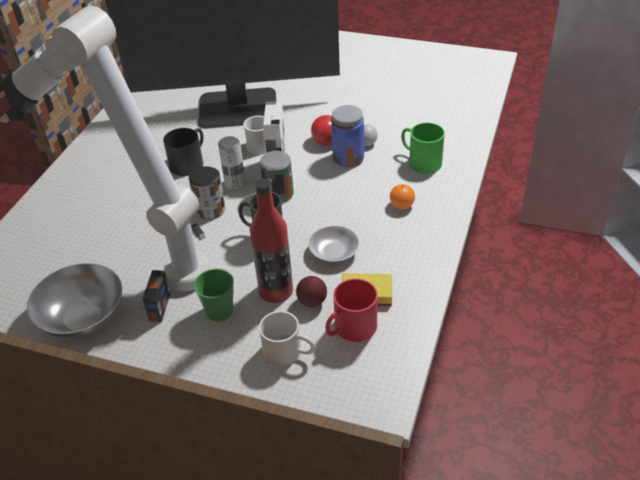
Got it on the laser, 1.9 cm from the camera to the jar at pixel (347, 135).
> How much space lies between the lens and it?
I think there's been a mix-up: it looks like 1.89 m, not 1.9 cm.
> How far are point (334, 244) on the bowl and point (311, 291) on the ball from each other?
0.21 m
